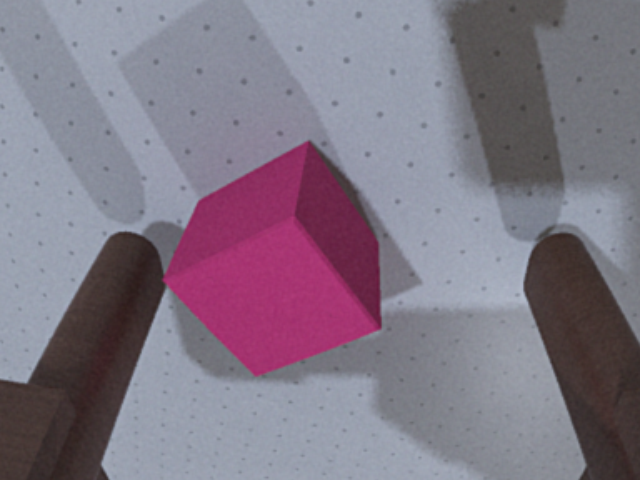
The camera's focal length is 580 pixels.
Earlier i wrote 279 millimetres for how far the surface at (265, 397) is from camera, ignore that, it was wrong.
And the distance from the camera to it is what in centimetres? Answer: 15.2
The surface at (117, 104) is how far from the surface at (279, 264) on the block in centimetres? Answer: 4.7
